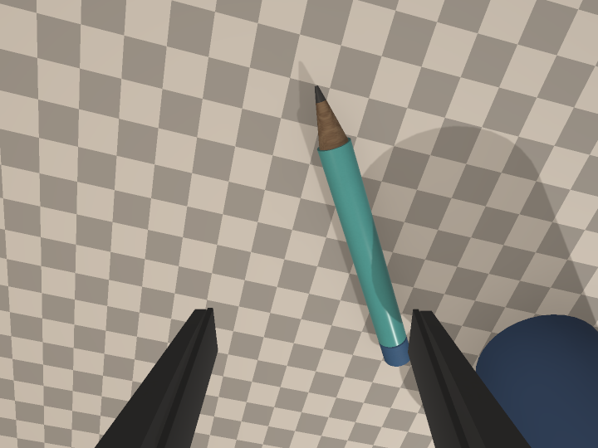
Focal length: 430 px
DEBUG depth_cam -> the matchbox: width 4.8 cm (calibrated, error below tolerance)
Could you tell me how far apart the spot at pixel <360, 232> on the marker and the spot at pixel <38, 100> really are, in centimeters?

14.9

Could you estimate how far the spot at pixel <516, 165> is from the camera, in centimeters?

19.2

